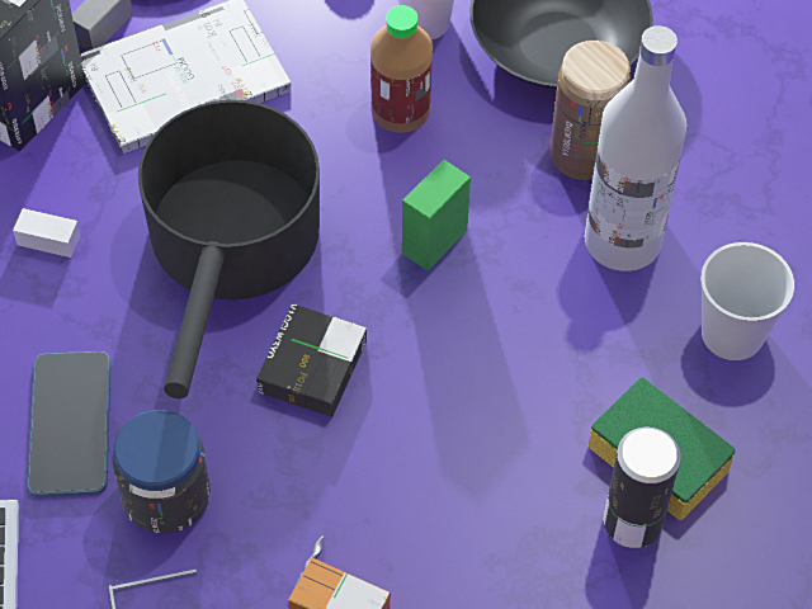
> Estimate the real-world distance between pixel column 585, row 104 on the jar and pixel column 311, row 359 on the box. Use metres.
0.35
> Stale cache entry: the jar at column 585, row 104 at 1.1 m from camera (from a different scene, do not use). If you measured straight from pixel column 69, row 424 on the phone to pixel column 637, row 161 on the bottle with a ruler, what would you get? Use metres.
0.57
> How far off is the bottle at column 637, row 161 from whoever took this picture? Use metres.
1.78
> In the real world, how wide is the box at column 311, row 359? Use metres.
0.08
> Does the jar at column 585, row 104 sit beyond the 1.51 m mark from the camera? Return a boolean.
True
